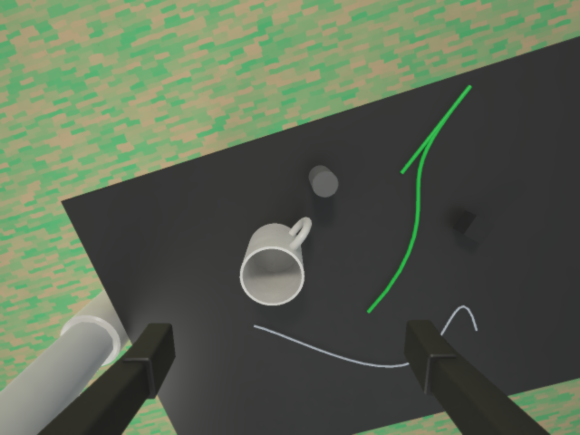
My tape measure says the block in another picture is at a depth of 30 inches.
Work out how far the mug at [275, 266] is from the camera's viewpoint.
19.1 inches
